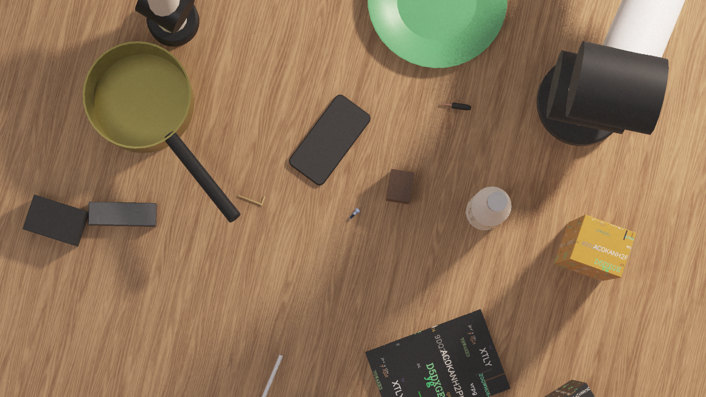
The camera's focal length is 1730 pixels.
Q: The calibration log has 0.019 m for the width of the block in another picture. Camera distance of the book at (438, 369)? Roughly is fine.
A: Along the camera's viewing axis, the book at (438, 369) is 2.8 m out.
